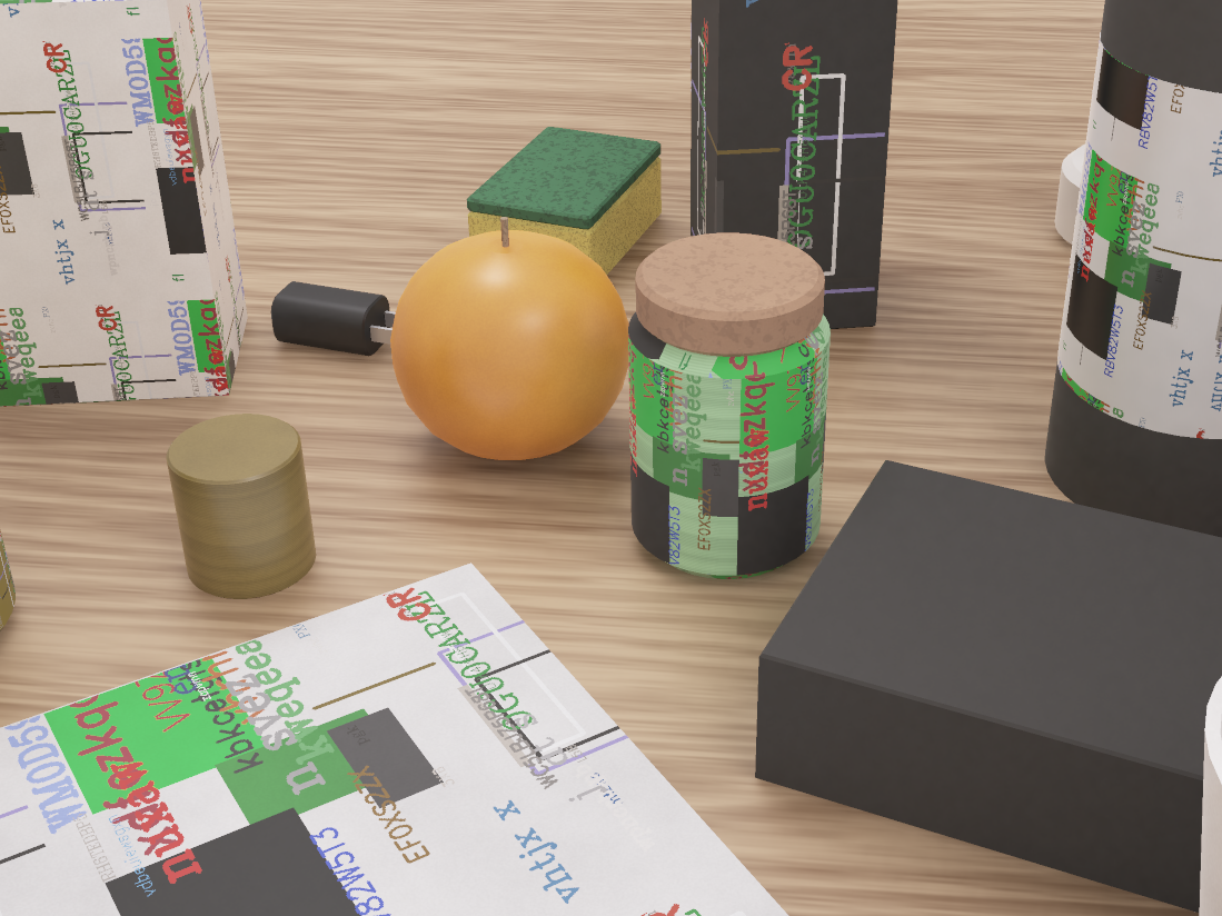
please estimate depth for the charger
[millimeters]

675 mm.

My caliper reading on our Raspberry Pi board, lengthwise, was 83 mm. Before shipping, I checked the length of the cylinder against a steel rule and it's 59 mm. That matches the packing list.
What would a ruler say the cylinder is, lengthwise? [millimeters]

59 mm.

